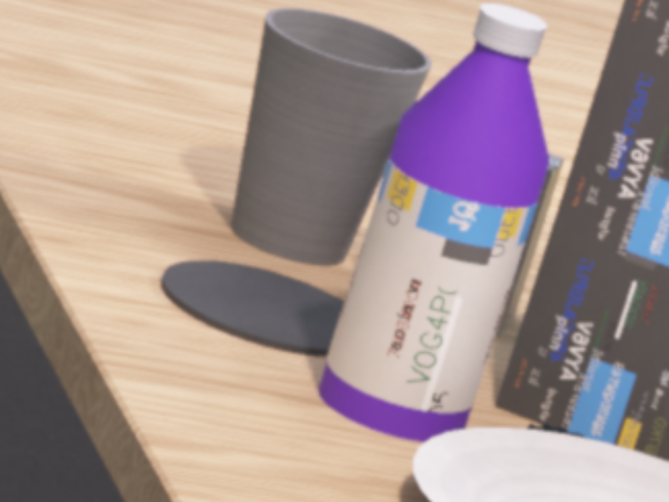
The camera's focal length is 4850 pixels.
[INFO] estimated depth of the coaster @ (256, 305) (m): 2.24
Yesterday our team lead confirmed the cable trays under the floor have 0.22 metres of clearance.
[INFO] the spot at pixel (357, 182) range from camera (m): 2.32
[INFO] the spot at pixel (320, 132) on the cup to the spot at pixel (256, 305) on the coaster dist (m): 0.11
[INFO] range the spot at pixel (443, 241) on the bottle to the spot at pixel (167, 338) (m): 0.14
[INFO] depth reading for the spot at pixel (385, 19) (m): 2.83
